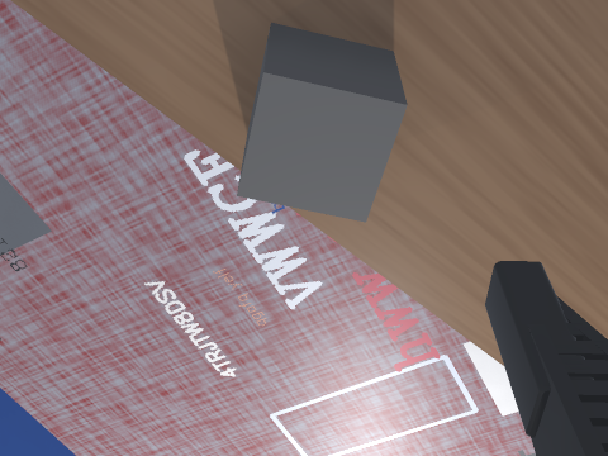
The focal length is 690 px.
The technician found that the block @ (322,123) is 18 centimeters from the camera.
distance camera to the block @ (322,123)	18 centimeters
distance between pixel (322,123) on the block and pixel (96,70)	7.8 centimeters
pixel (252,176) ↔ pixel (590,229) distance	12.7 centimeters
